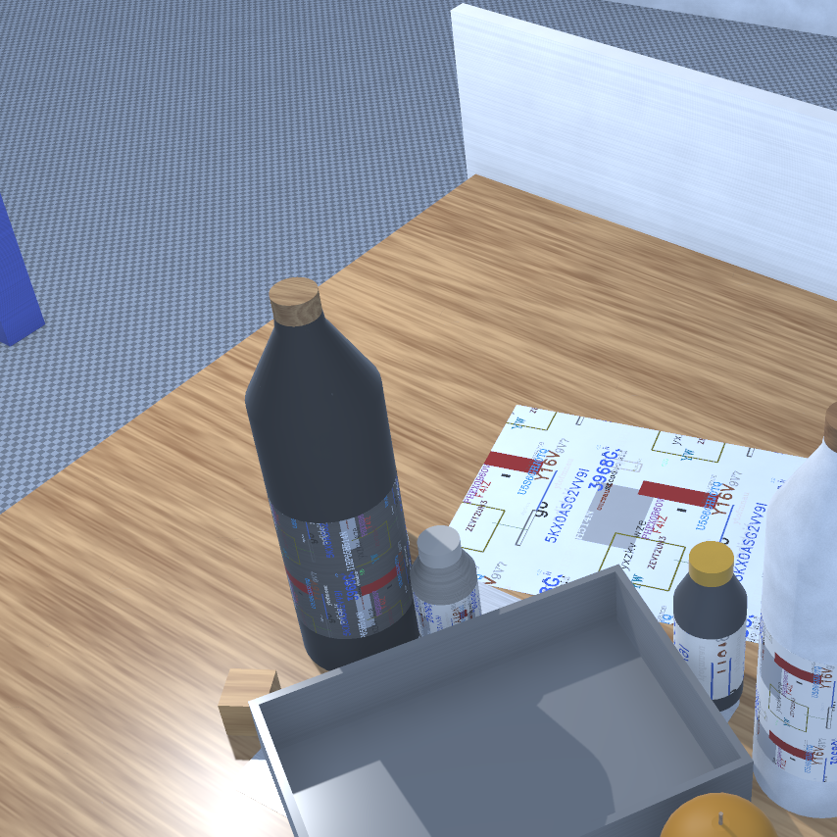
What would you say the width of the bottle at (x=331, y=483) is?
8.6 cm
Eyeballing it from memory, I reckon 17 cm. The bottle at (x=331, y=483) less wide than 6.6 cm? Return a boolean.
false
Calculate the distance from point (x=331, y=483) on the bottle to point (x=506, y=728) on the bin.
21.9 cm
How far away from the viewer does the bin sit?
102.8 cm
